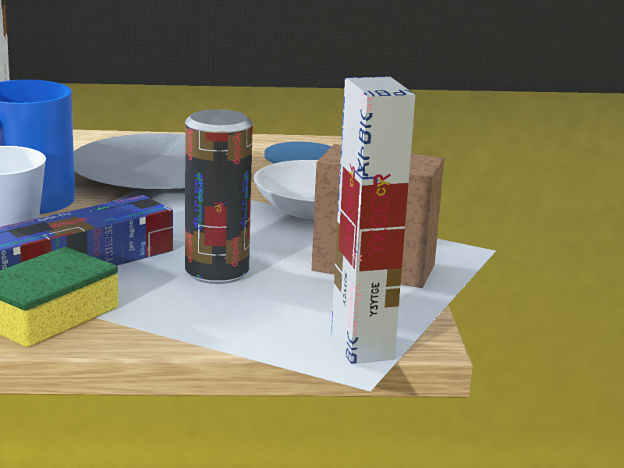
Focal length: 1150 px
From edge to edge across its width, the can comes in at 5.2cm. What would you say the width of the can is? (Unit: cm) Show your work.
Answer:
Physical size = 5.2 cm (as stated)
So the width is 5.2 cm.
